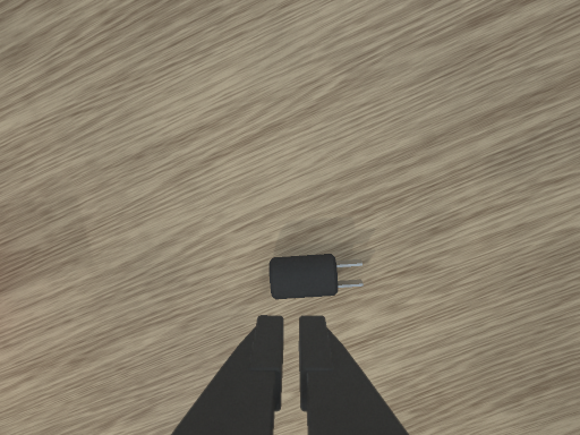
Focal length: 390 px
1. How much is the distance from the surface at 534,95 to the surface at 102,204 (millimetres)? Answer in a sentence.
I'd say 248 millimeters.
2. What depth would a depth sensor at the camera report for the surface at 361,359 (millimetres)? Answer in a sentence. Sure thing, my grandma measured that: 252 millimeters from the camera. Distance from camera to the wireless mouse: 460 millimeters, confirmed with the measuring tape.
It's 252 millimeters away.
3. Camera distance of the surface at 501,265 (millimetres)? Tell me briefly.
234 millimeters from the camera.
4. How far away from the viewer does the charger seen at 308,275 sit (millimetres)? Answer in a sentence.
The depth is 214 millimeters.
